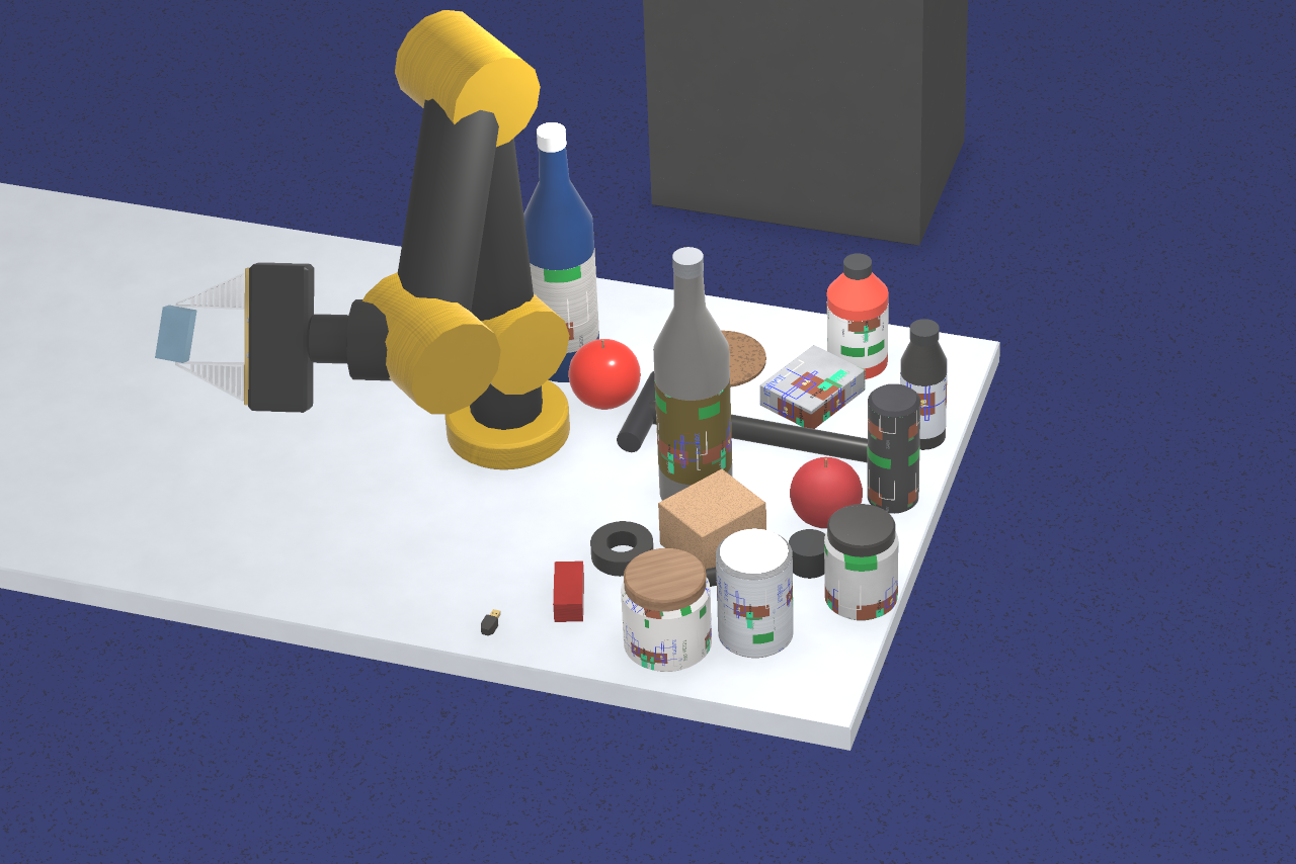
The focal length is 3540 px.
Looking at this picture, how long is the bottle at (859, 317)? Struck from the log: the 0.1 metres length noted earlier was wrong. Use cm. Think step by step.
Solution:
Depth ≈ 375.1 cm
Edges: (857, 254), (857, 365)
Size in pixels = 365 − 254 = 111 px
Actual size = depth × size in pixels / focal length = 375.1 × 111 / 3540 = 11.8 cm
